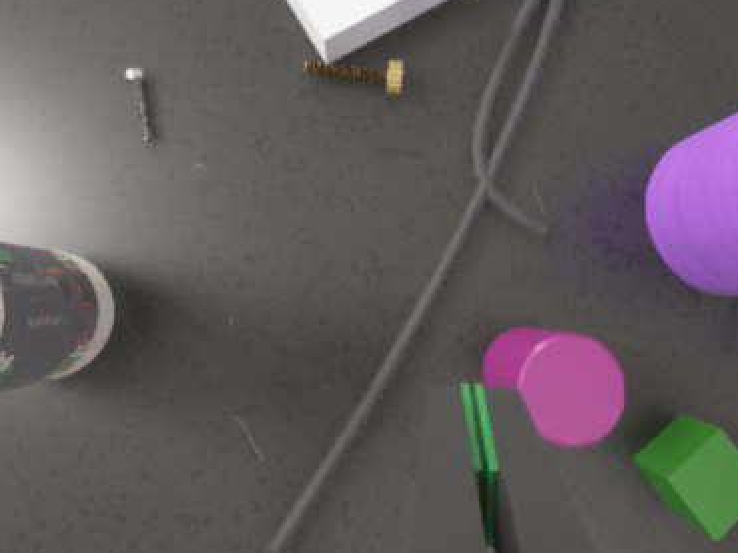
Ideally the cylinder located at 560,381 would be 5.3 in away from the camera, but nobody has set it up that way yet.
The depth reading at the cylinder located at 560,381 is 7.8 in.
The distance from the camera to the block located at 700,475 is 9 in.
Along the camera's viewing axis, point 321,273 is 10.1 in out.
